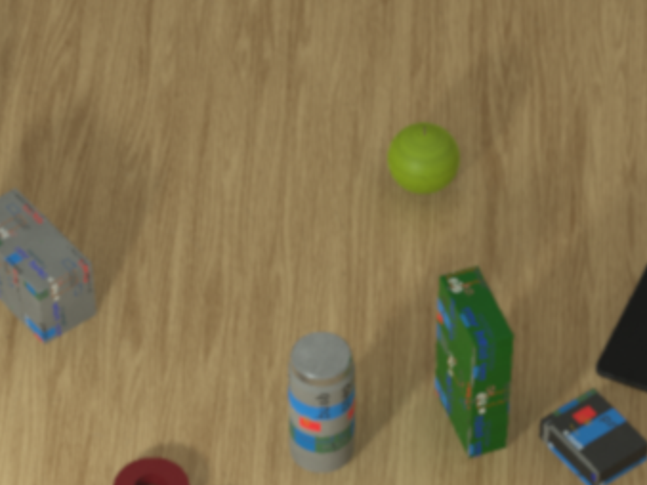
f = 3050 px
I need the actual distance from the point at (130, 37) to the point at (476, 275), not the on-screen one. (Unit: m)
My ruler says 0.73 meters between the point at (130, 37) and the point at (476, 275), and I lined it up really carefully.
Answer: 0.73 meters
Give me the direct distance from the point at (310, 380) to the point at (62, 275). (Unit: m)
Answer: about 0.36 meters
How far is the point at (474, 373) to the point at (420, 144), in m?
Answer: about 0.42 meters
